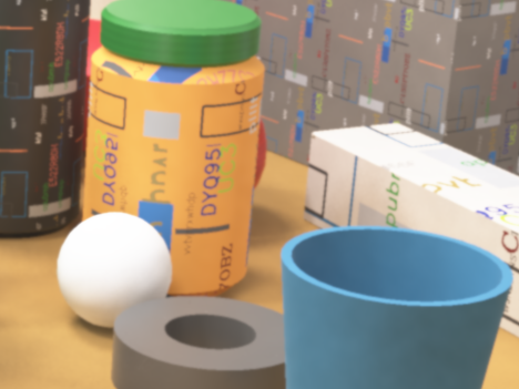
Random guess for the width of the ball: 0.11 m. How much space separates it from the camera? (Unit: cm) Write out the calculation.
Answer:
Actual size ≈ 4.2 cm
Edges: (63, 295), (161, 238)
Size in pixels = √((161 − 63)² + (295 − 238)²) = 113 px
Focal length ≈ 1860 px
Depth = focal length × actual size / size in pixels = 1860 × 4.2 / 113 = 69.1 cm
